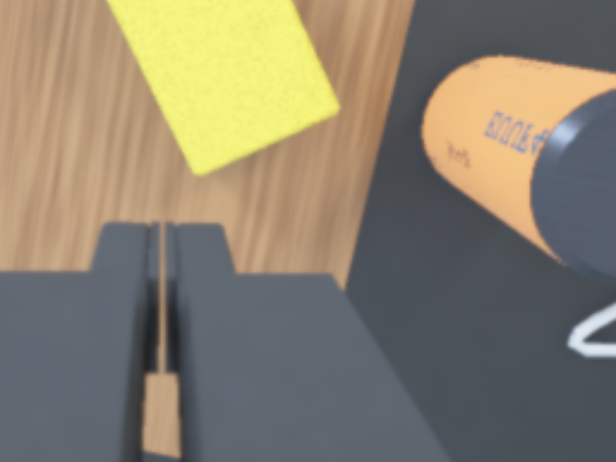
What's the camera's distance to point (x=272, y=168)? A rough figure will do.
Point (x=272, y=168) has a depth from the camera of 0.35 m.
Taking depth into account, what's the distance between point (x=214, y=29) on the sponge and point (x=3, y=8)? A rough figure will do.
From point (x=214, y=29) on the sponge to point (x=3, y=8) it is 0.11 m.
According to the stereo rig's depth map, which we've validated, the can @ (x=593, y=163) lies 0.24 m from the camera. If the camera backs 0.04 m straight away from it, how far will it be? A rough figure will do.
It works out to 0.28 m.
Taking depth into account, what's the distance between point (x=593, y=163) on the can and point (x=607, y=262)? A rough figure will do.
Measured in 3D, the distance from point (x=593, y=163) on the can to point (x=607, y=262) is 0.03 m.
